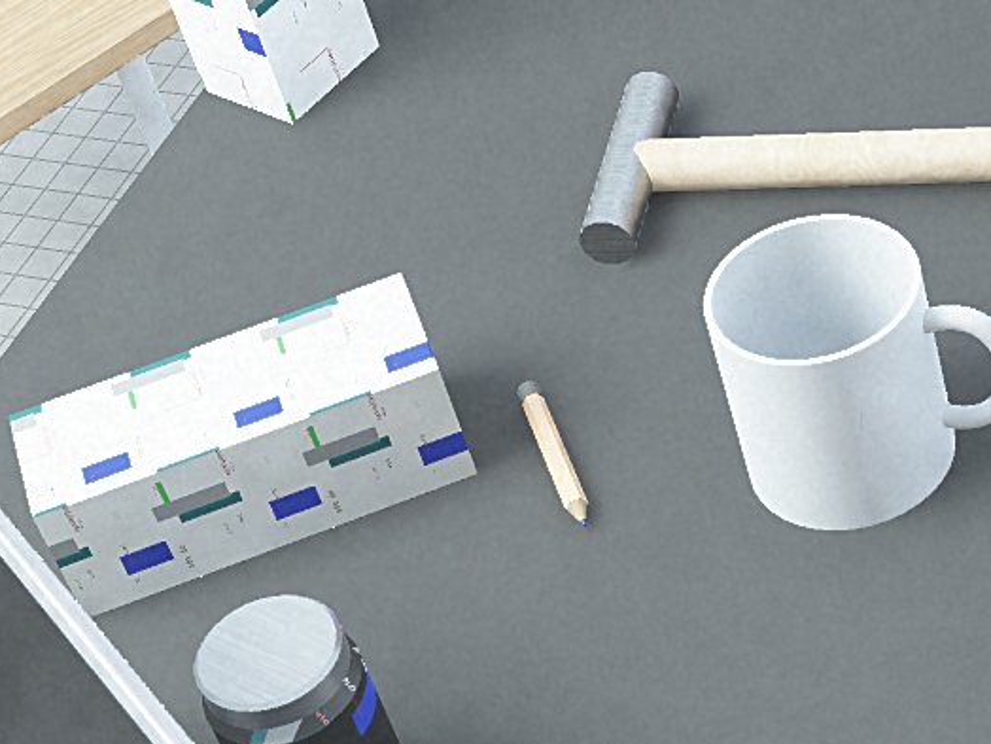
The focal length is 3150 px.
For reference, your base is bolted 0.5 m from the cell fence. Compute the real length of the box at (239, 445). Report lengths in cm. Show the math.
Distance ≈ 136.8 cm
Edge pixels: (34, 522), (439, 372)
Size in pixels = √((439 − 34)² + (522 − 372)²) = 432 px
Real size = distance × size in pixels ÷ focal length = 136.8 × 432 ÷ 3150 = 18.8 cm
